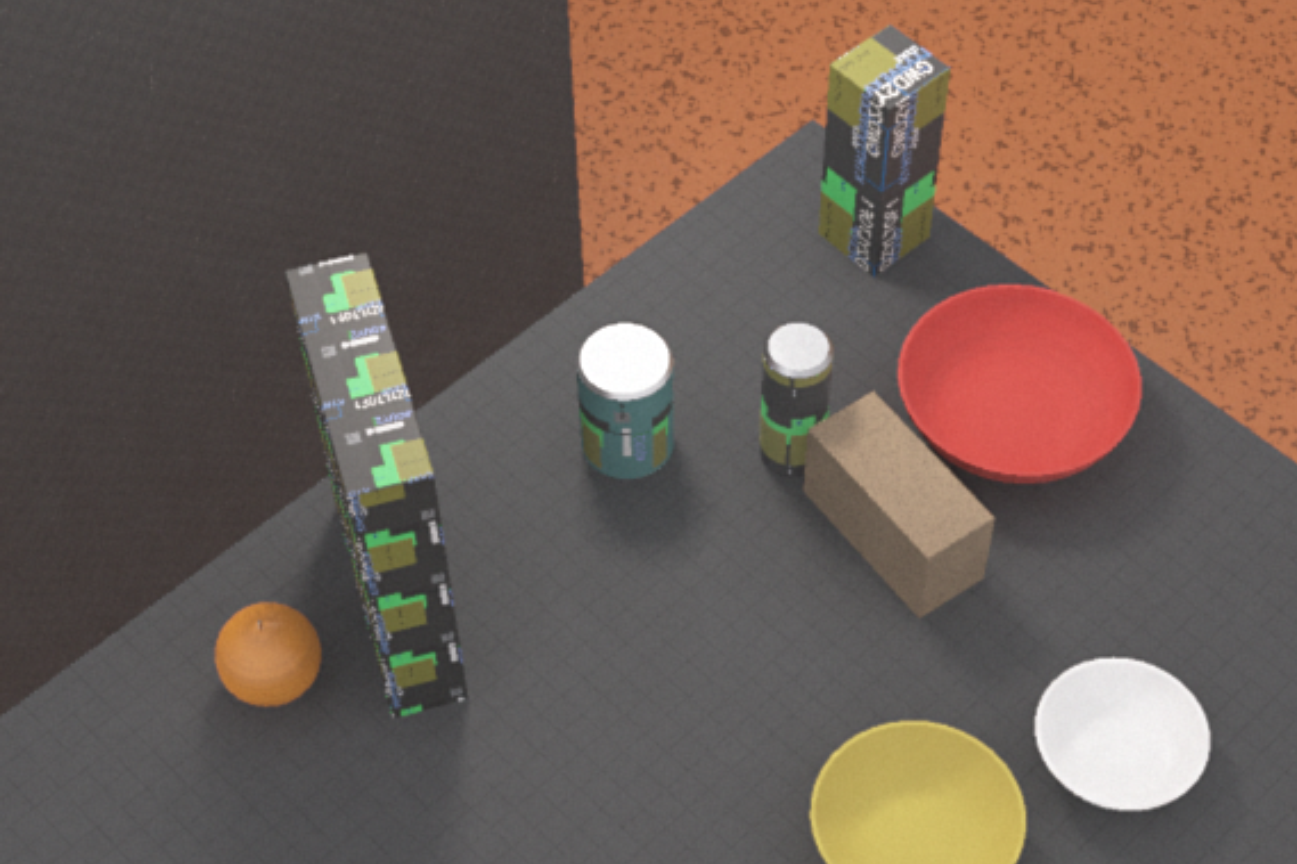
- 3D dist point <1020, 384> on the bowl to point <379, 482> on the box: 0.62 m
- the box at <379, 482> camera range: 1.49 m
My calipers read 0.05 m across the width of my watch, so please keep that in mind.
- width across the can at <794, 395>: 0.05 m
